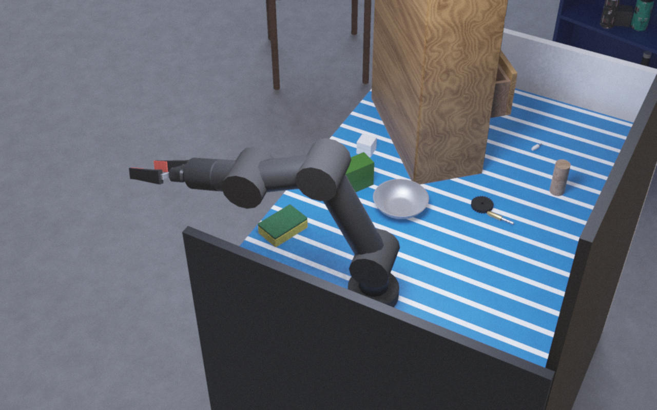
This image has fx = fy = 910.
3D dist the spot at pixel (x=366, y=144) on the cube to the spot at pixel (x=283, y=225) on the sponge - 0.34 m.
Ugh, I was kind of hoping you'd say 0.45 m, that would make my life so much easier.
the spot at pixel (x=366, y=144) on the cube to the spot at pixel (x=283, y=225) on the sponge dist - 0.34 m.
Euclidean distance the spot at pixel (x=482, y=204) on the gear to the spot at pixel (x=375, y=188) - 0.25 m.
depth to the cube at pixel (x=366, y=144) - 2.22 m.
